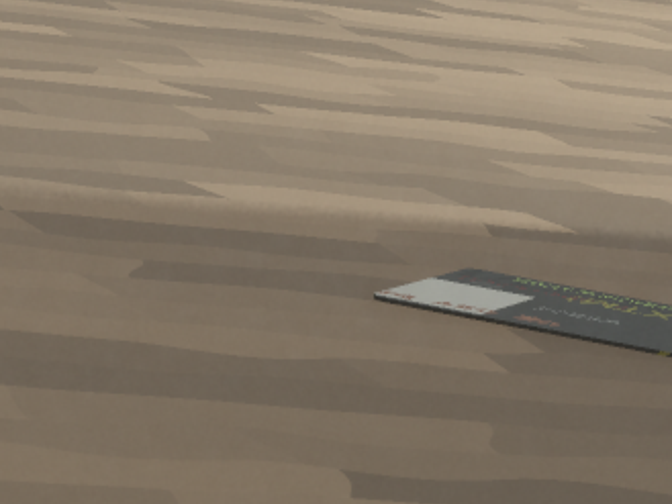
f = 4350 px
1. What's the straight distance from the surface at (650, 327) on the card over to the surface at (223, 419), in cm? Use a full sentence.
Between the surface at (650, 327) on the card and the surface at (223, 419), the distance is 15.5 cm.
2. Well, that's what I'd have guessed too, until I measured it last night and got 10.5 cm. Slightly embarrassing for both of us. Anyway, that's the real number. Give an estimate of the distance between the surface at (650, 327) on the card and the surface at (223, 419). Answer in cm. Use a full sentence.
The vector from the surface at (650, 327) on the card to the surface at (223, 419) has a length of 10.5 cm.
